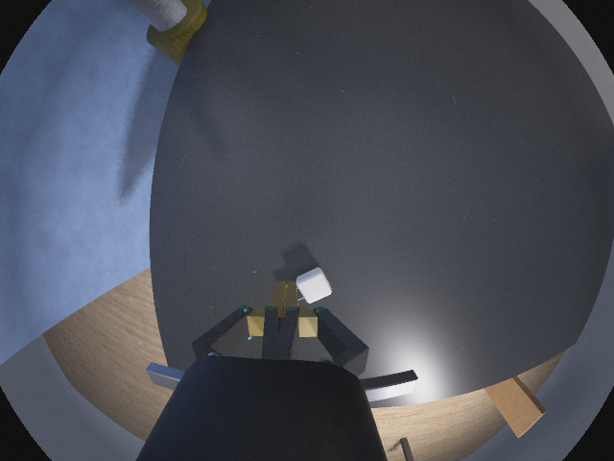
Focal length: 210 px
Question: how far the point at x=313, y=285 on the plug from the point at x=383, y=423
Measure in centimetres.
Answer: 179.8 centimetres

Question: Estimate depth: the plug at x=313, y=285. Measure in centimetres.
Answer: 20.2 centimetres

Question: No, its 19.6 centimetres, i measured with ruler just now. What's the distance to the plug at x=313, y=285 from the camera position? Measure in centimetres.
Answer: 19.6 centimetres

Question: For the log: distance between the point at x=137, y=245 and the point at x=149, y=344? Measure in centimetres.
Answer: 96 centimetres

